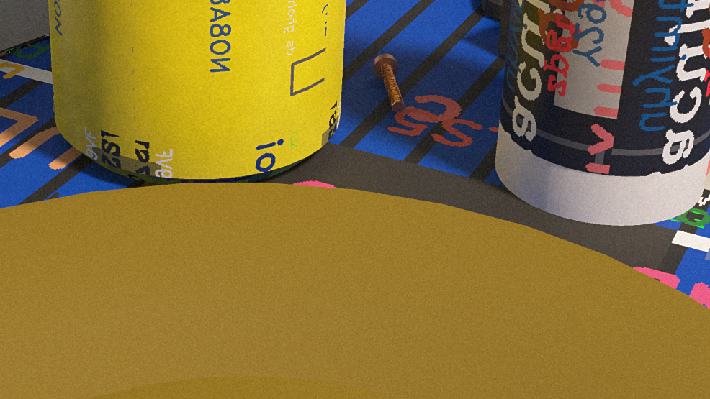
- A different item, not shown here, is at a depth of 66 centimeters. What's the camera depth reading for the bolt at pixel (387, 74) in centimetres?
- 47.6 cm
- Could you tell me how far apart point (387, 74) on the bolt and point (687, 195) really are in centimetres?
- 10.4 cm
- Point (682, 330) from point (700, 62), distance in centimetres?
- 9 cm
